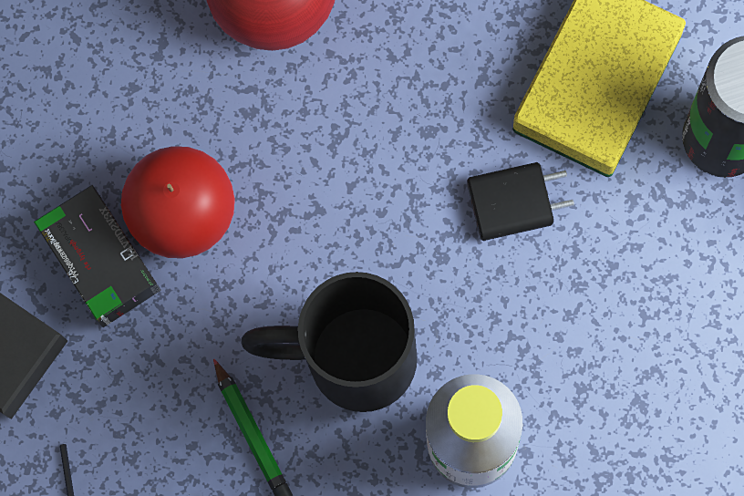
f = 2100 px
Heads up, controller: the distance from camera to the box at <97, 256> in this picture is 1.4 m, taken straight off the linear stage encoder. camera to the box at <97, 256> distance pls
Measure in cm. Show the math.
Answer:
Distance from the camera ≈ 140.0 cm (from the question)
Answer: 140.0 cm
